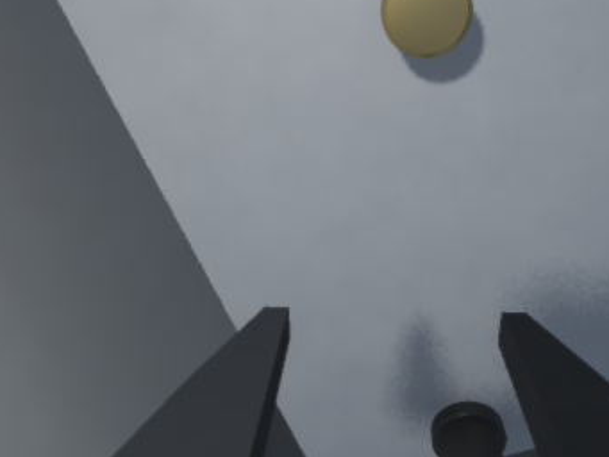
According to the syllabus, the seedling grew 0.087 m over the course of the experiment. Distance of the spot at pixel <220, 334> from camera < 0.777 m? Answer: nope
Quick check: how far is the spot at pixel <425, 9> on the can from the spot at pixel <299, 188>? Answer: about 0.247 m
